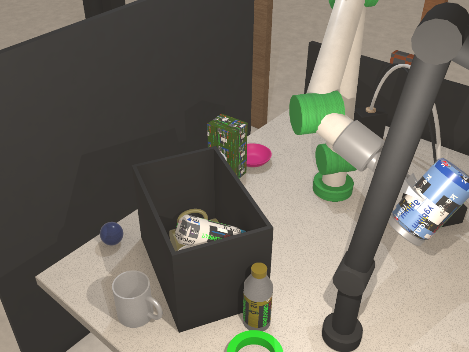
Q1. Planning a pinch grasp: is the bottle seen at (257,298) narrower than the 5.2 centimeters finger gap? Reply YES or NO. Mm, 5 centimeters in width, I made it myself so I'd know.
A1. YES

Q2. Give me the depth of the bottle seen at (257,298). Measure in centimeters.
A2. approximately 91.6 centimeters

